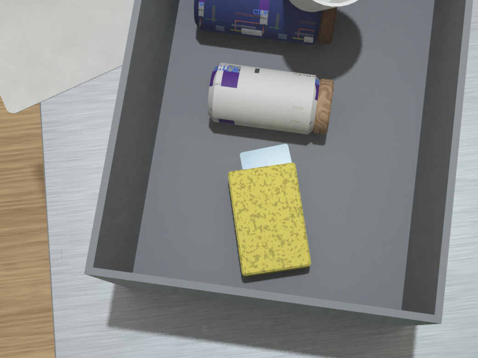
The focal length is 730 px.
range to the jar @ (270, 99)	75 centimeters.
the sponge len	11.1 centimeters.
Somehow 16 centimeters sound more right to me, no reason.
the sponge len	11.1 centimeters.
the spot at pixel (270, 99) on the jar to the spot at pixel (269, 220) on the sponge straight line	12.4 centimeters.
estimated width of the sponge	7.1 centimeters.
